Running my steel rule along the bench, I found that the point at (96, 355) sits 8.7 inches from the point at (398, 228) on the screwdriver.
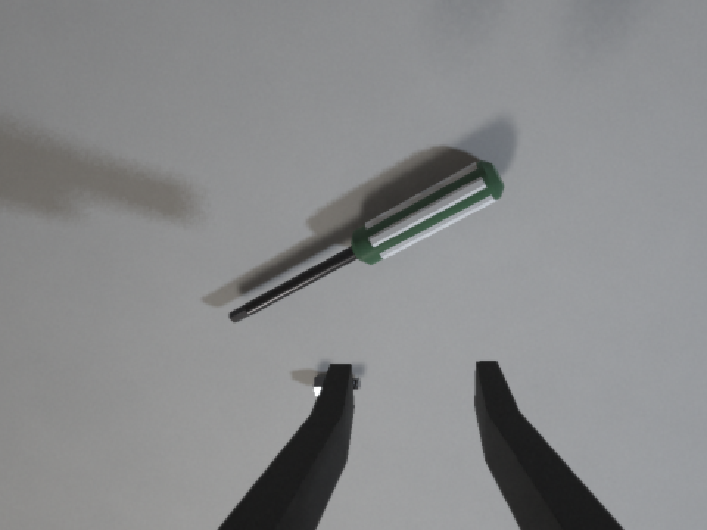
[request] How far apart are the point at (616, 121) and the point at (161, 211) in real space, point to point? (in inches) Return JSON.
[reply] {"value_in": 9}
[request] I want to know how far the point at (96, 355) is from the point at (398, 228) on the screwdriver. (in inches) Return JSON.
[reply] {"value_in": 8.7}
